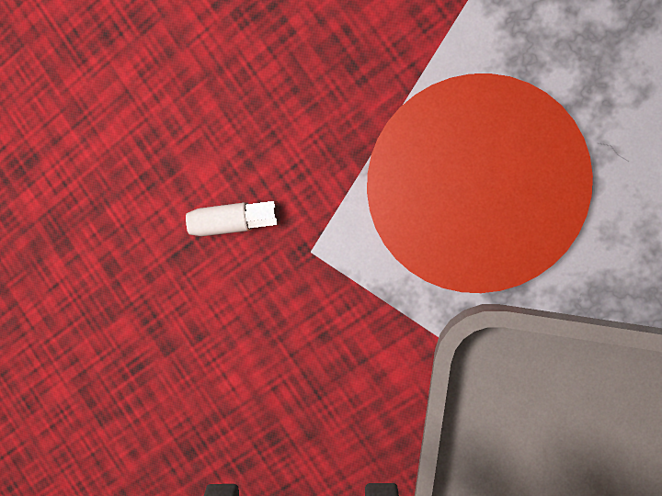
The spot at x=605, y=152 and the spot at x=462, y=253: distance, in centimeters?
7.7 cm
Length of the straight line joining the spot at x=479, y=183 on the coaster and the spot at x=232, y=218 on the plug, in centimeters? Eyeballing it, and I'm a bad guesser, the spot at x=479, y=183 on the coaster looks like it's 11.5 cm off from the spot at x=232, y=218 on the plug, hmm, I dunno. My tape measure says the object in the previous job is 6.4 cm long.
11.8 cm
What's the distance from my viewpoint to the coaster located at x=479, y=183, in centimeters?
25.4 cm
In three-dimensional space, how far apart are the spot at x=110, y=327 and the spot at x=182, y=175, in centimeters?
9.2 cm
